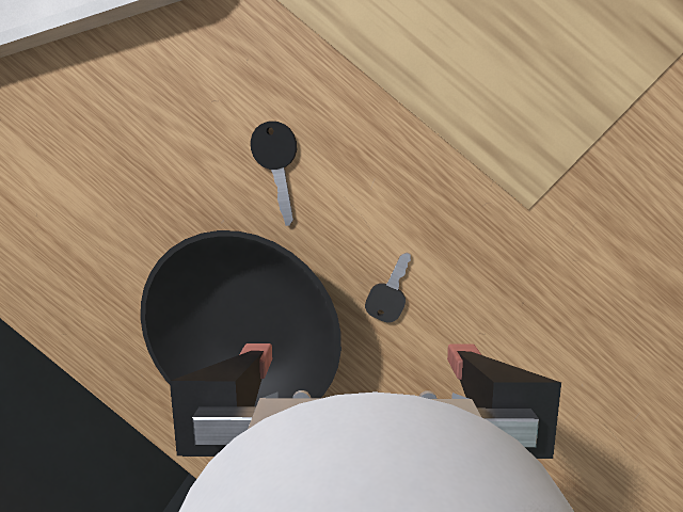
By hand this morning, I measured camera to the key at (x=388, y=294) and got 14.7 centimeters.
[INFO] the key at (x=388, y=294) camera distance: 14.7 centimeters
